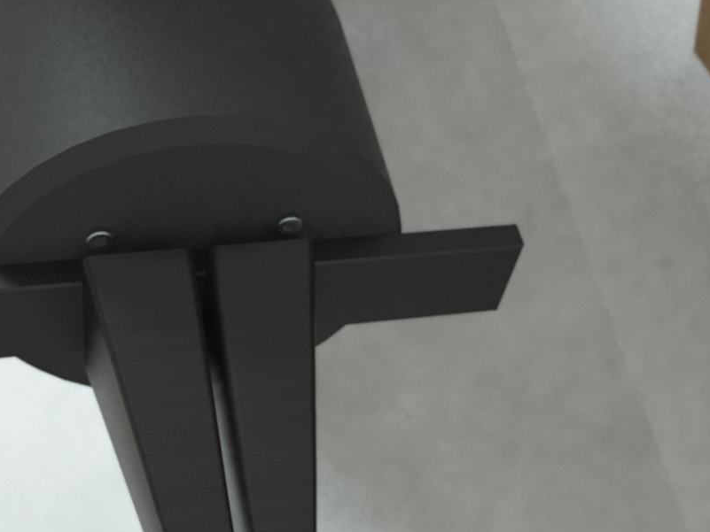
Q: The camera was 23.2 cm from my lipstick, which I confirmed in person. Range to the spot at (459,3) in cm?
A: 43 cm
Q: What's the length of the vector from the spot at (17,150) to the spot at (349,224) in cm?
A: 6.2 cm
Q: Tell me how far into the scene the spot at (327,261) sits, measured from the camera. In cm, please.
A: 22.5 cm
